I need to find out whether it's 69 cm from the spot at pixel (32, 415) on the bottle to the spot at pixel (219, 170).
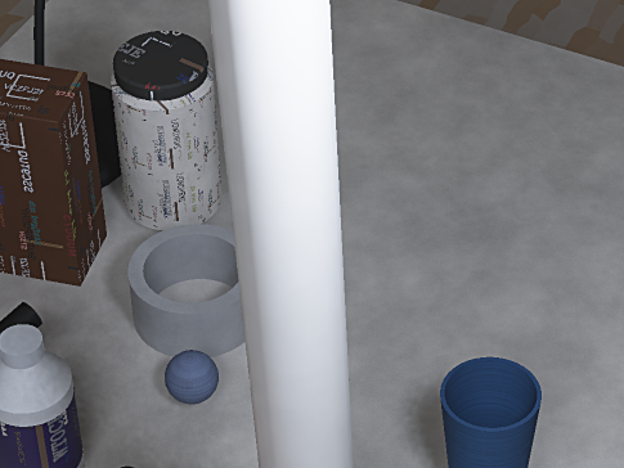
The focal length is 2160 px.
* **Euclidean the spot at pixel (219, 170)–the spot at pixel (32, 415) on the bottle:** 33 cm
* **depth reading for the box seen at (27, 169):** 162 cm
